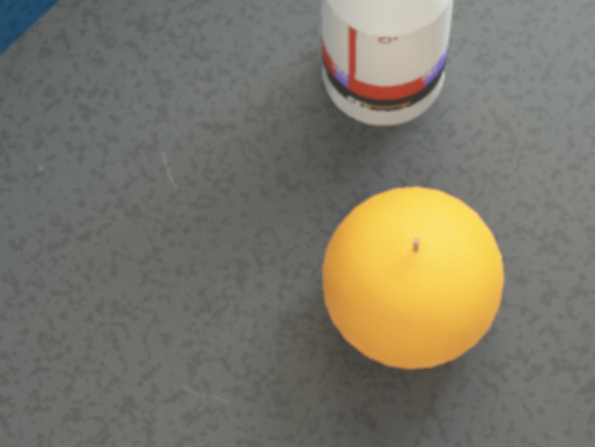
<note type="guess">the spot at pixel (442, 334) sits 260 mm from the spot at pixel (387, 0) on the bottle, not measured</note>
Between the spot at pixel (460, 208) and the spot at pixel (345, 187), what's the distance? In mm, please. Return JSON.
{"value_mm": 77}
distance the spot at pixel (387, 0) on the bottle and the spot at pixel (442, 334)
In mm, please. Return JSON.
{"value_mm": 130}
